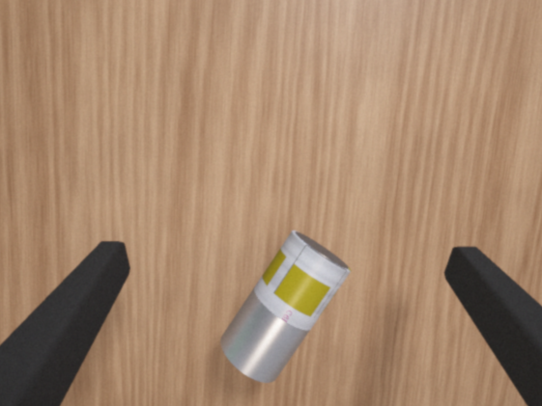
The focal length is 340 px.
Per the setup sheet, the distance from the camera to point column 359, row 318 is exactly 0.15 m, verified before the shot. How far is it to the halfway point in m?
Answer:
That comes to 0.075 m.
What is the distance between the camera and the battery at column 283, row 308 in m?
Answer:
The camera is 0.12 m from the battery at column 283, row 308.
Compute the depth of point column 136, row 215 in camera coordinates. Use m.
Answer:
0.14 m.
